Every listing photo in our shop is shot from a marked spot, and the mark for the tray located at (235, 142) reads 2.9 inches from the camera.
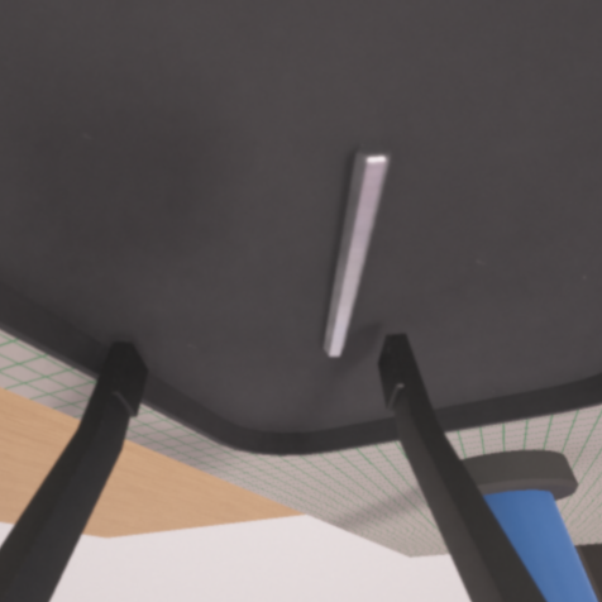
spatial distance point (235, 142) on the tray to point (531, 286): 3.7 inches
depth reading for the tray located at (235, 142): 2.9 inches
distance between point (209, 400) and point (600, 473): 13 inches
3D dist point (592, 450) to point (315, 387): 8.8 inches
